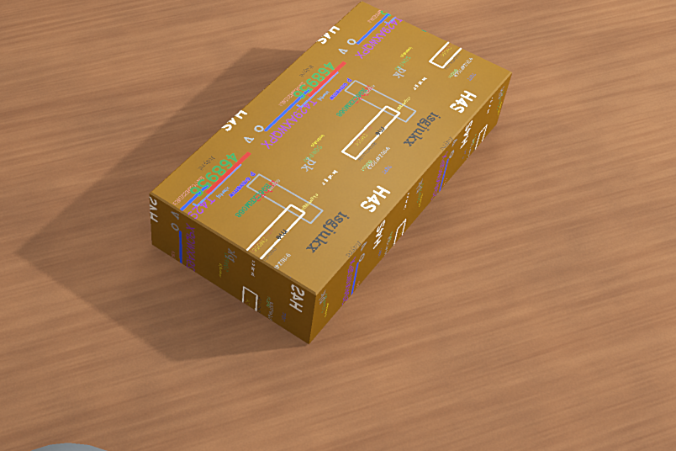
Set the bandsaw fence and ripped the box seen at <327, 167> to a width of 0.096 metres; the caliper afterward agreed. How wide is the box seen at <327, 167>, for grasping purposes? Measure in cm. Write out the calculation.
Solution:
True size = 9.6 cm (your figure)
Answer: 9.6 cm
